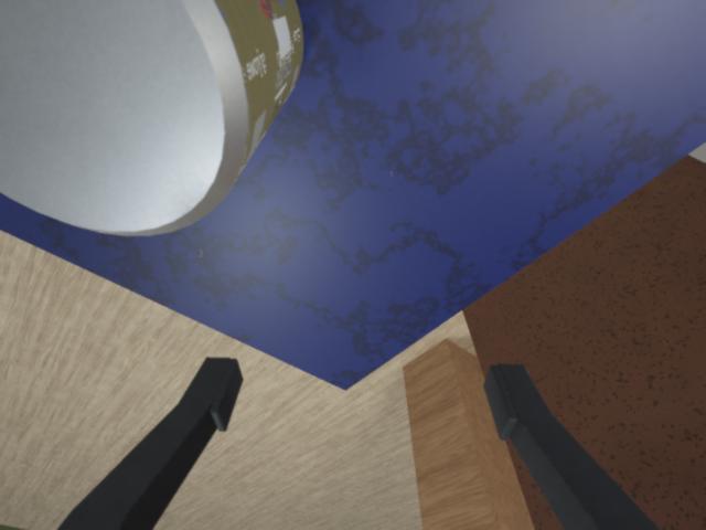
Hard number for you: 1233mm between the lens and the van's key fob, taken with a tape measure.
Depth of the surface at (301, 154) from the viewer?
189mm, roughly.

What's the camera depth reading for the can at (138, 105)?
That's 71mm.

